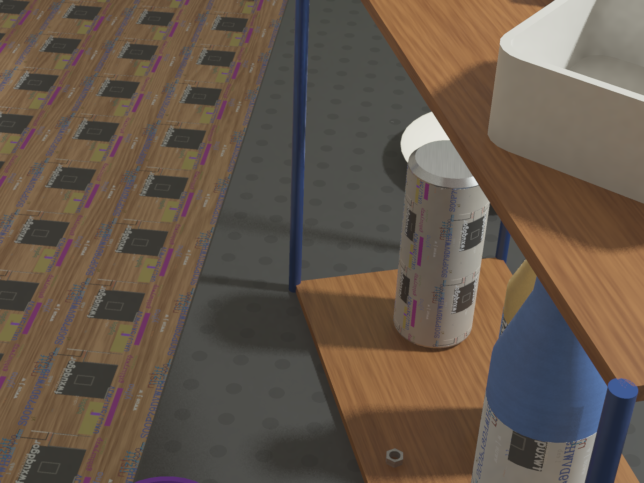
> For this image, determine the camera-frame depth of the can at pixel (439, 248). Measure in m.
0.719 m
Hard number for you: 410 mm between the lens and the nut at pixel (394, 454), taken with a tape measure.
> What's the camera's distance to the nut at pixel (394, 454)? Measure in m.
0.41 m
